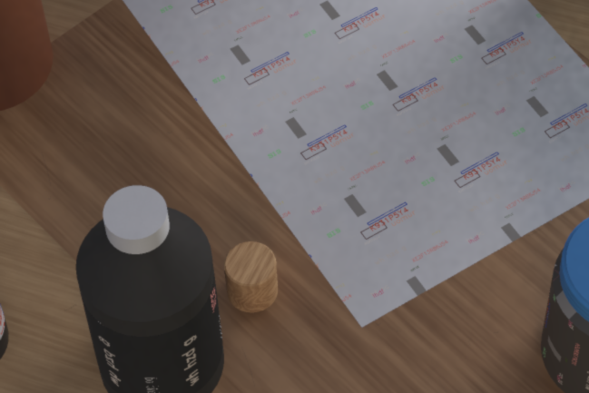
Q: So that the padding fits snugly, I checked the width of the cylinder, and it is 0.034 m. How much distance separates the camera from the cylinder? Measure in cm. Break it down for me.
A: Physical span ≈ 3.4 cm (as stated)
Endpoints: (225, 278), (276, 275)
Span in the image = √((276 - 225)² + (278 - 275)²) = 51 px
Focal length ≈ 1790 px
Depth = focal length × physical span / span in the image = 1790 × 3.4 / 51 = 119.3 cm
